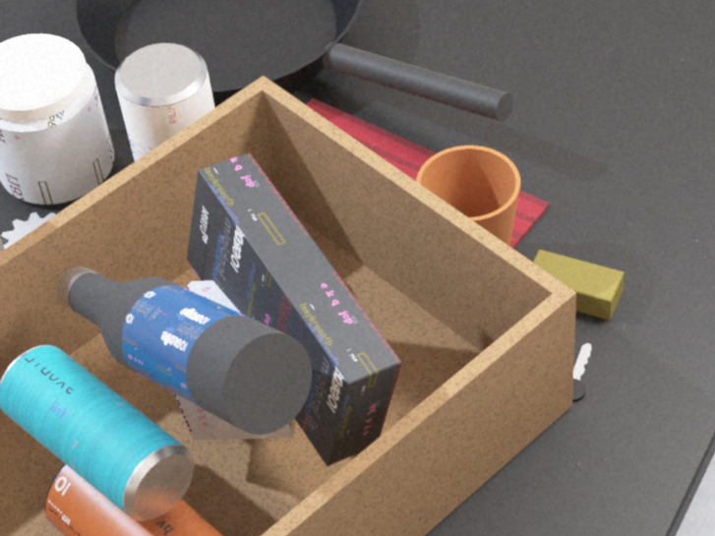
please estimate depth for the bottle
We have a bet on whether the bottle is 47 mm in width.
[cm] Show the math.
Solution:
Actual size ≈ 5.7 cm
Edge pixels: (160, 384), (203, 297)
Apparent size = √((203 − 160)² + (384 − 297)²) = 97 px
Focal length ≈ 1700 px
Distance from the camera = focal length × actual size ÷ apparent size = 1700 × 5.7 ÷ 97 = 99.9 cm
